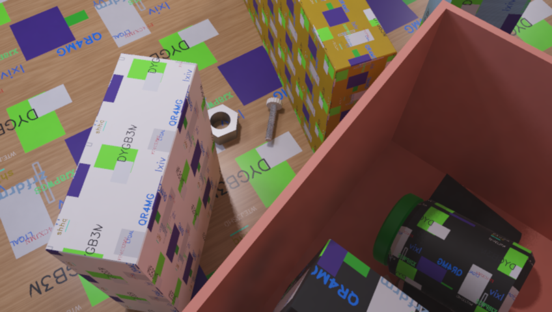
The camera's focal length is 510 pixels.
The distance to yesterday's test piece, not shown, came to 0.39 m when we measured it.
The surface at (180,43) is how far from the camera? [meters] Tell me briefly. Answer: 0.668 m.
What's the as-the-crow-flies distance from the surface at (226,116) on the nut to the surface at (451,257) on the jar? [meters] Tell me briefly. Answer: I get 0.305 m.
